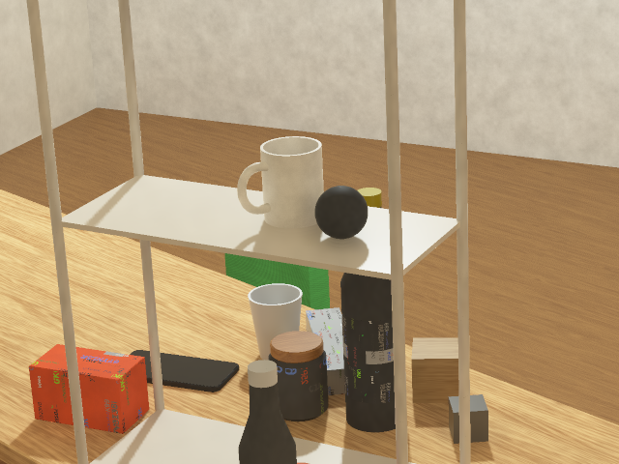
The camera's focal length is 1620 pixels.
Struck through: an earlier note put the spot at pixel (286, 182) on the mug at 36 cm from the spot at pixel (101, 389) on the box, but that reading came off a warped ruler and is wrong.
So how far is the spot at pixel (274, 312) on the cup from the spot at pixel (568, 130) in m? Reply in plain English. Measured point to point, the spot at pixel (274, 312) on the cup and the spot at pixel (568, 130) are 3.38 metres apart.
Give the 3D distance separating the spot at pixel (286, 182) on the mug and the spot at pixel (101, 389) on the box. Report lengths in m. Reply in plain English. The Euclidean distance from the spot at pixel (286, 182) on the mug to the spot at pixel (101, 389) on the box measures 0.43 metres.
